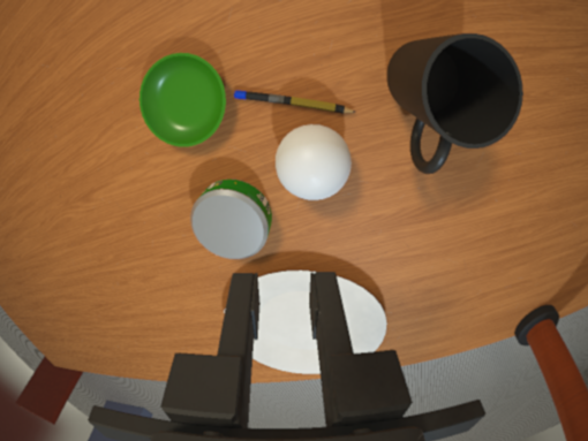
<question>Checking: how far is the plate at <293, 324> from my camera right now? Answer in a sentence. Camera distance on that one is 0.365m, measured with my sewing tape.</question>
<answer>Along the camera's viewing axis, the plate at <293, 324> is 0.365m out.</answer>
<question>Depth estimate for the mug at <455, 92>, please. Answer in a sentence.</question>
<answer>The camera is separated from the mug at <455, 92> by 0.21m.</answer>
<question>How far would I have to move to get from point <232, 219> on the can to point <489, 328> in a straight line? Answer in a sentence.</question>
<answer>Measured point to point, point <232, 219> on the can and point <489, 328> are 0.382m apart.</answer>
